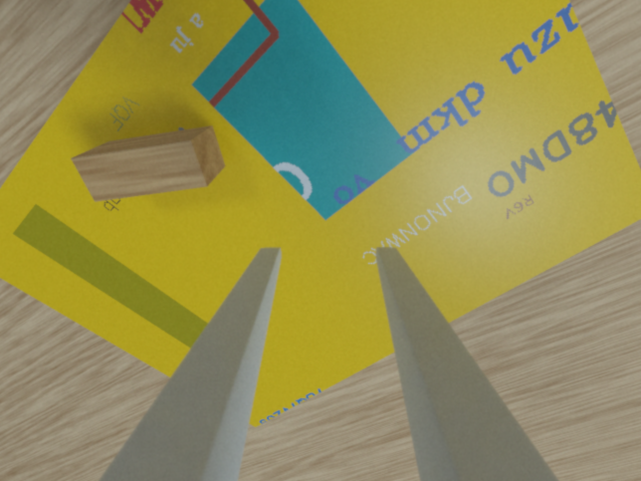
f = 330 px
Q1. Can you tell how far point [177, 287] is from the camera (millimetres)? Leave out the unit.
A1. 233

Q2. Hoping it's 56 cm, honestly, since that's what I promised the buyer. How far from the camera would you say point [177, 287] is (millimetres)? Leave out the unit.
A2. 233

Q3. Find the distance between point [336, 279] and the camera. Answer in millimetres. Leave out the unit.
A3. 223

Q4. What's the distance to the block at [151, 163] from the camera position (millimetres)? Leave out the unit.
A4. 154

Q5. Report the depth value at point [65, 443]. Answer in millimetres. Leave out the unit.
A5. 349

